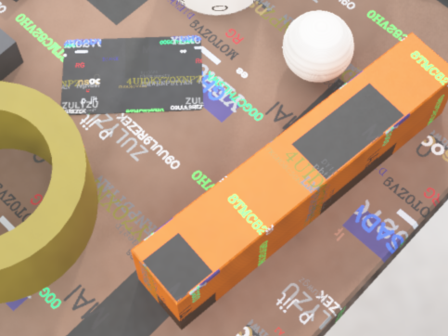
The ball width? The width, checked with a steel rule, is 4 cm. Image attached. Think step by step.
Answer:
True span = 4.0 cm (given)
No estimate is needed, so the answer is 4.0 cm.
